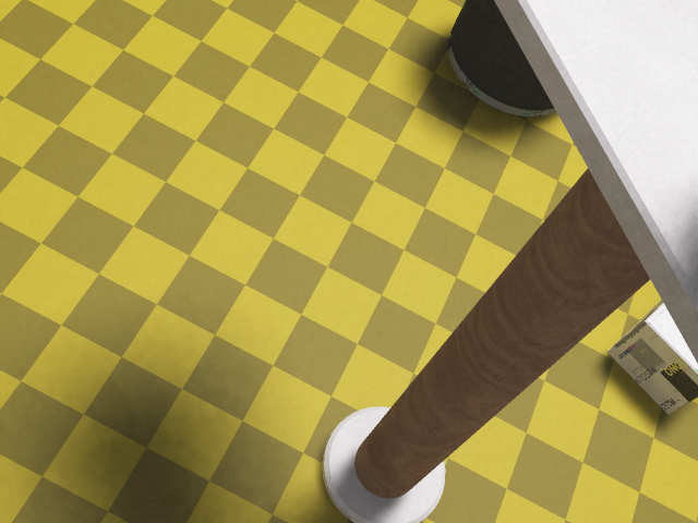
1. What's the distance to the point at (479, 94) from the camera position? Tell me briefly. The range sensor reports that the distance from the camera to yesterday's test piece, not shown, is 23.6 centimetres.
The range from the camera to the point at (479, 94) is 52.7 centimetres.
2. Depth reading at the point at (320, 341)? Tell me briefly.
The range from the camera to the point at (320, 341) is 43.6 centimetres.
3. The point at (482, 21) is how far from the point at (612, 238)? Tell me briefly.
As the crow flies, the point at (612, 238) to the point at (482, 21) is 31.7 centimetres.
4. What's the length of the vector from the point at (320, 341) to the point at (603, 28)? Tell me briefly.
Going straight from the point at (320, 341) to the point at (603, 28) covers 28.1 centimetres.
